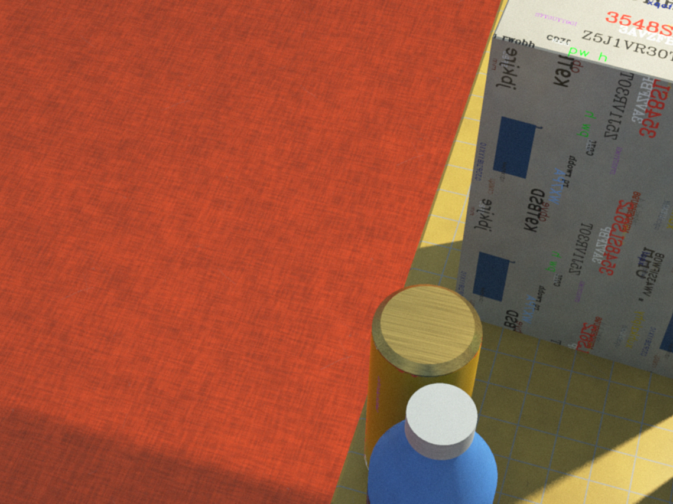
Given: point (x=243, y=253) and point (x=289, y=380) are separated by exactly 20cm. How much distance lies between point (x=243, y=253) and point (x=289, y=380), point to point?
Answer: I get 20cm.
